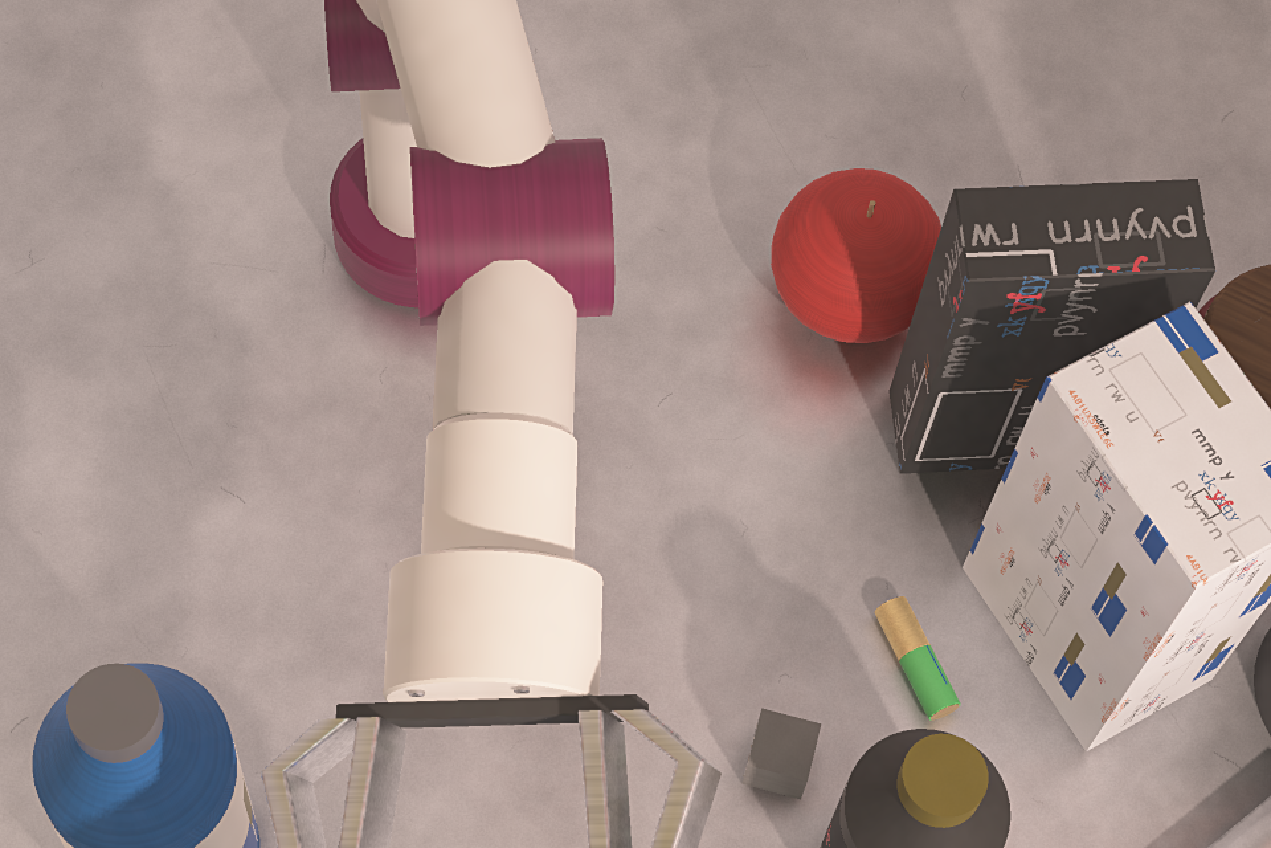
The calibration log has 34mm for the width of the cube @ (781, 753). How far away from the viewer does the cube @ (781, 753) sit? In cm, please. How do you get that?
Real size = 3.4 cm, as given
Opposite edges: (751, 746), (811, 761)
Size in the image = √((811 − 751)² + (761 − 746)²) = 62 px
Focal length ≈ 2580 px
Distance from the camera = focal length × real size ÷ size in the image = 2580 × 3.4 ÷ 62 = 141.5 cm
